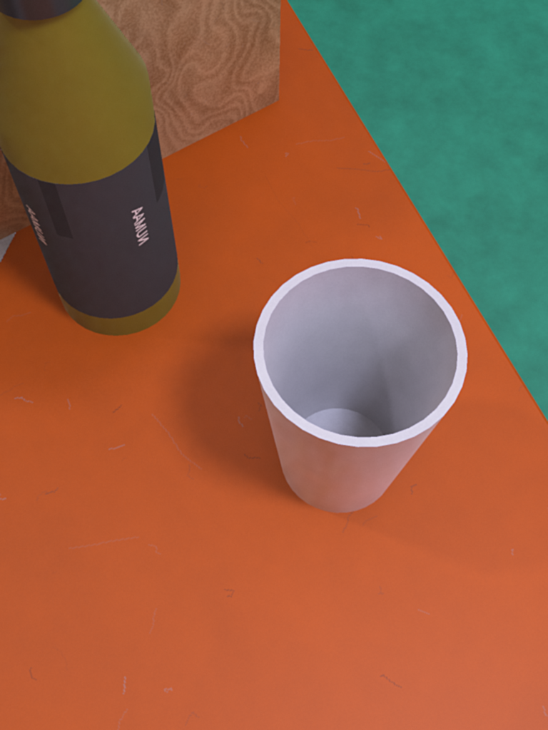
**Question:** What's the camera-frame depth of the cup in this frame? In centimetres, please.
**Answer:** 34

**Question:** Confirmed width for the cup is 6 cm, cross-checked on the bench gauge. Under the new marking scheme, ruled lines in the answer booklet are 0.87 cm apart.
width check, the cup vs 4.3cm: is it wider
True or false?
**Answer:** True

